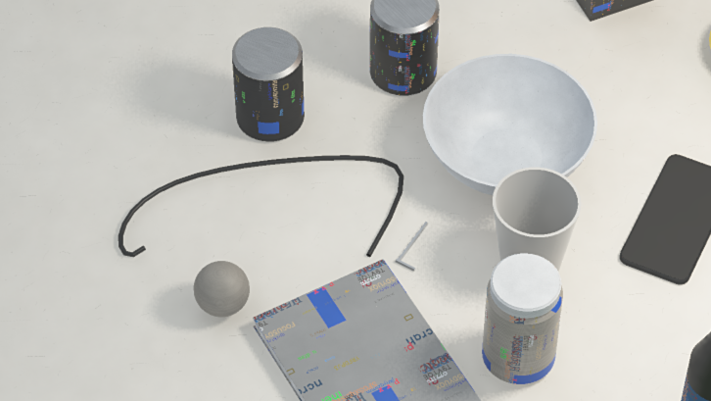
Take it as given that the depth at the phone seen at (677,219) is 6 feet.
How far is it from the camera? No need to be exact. 6 feet.
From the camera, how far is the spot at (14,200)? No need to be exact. 6 feet.
